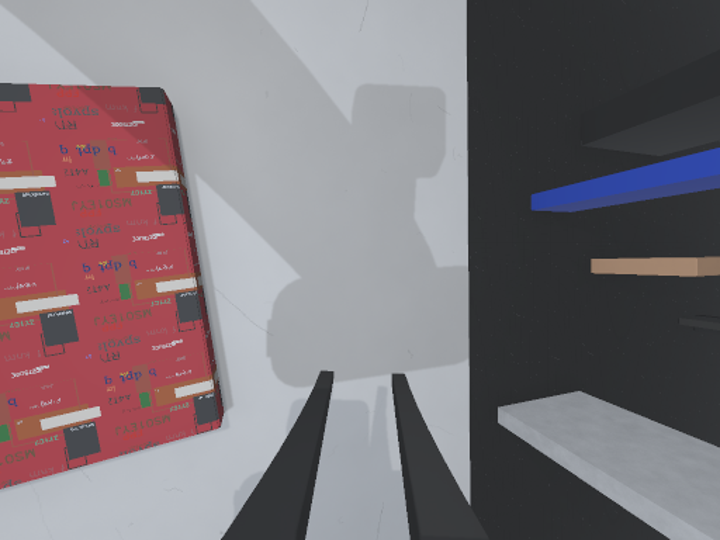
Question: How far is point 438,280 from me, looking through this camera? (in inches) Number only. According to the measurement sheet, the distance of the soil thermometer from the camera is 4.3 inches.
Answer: 9.1

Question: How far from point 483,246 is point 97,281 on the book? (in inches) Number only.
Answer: 54.3

